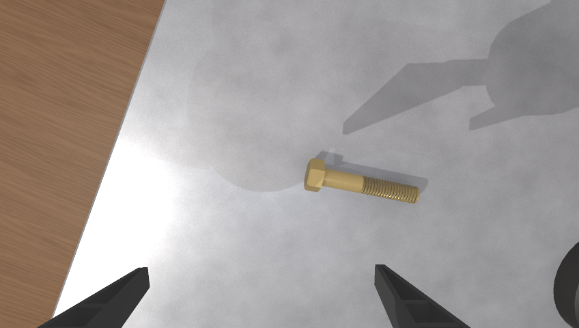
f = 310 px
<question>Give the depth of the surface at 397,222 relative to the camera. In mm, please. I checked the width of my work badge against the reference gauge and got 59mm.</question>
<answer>222mm.</answer>
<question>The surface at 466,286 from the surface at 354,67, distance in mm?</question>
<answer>180mm.</answer>
